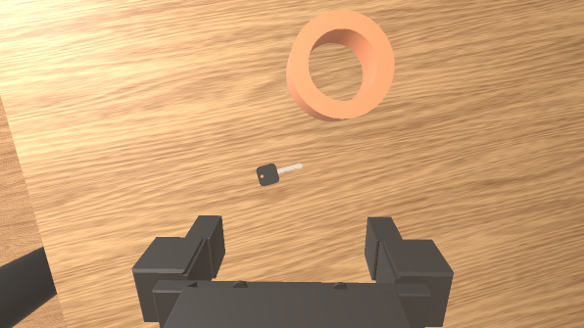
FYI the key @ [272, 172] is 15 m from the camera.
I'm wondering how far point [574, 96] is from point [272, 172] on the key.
16.5 inches
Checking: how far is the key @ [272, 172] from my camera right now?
15 m can't be right. It looks like about 14.8 inches.
